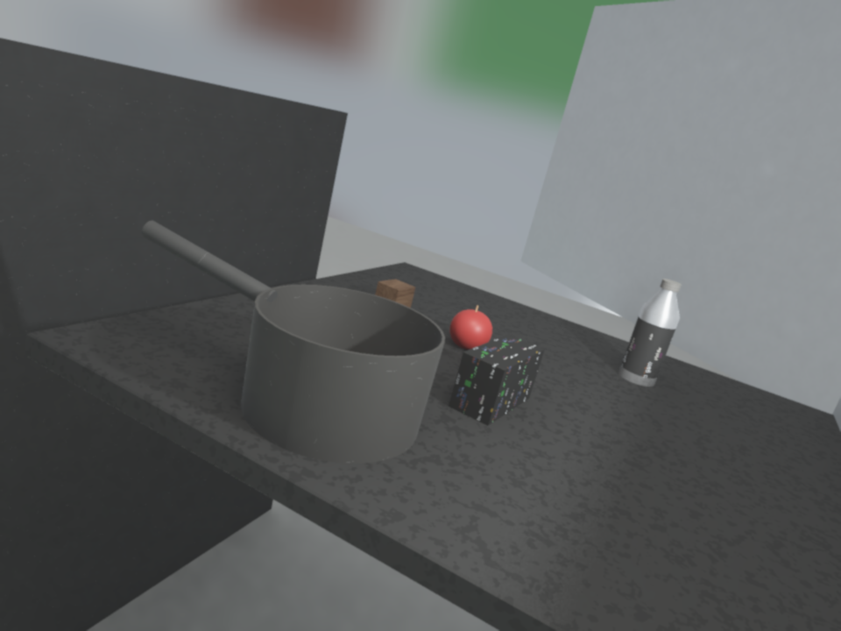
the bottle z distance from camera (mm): 1010
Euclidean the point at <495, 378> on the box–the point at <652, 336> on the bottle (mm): 395
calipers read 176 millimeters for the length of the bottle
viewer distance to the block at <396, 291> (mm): 1068
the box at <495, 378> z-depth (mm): 739
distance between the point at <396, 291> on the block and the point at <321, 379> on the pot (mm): 509
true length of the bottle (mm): 176
